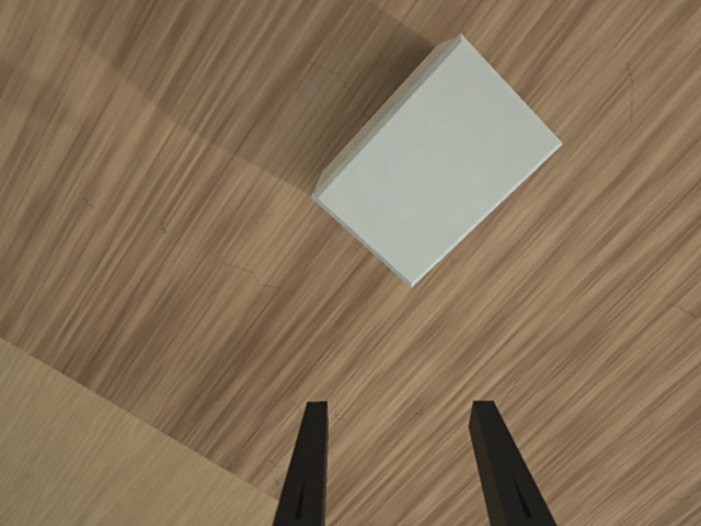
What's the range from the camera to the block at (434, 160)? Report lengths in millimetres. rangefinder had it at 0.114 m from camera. 114 millimetres
